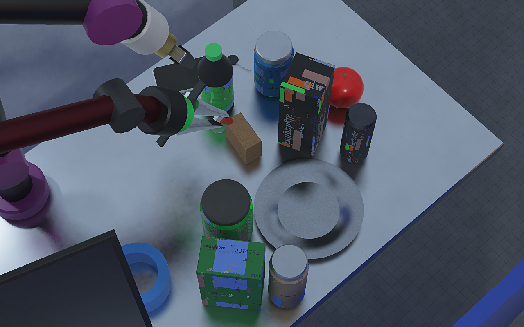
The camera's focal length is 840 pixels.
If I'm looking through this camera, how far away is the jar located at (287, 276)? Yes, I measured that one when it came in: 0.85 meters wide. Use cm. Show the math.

0.85 meters can't be right, so I'll go by the picture.
Actual size: about 6.1 cm
Edges: (268, 275), (307, 276)
Size in the image = sqrt((307 - 268)^2 + (276 - 275)^2) = 39 px
Depth = focal length * actual size / size in the image = 840 * 6.1 / 39 = 131.4 cm
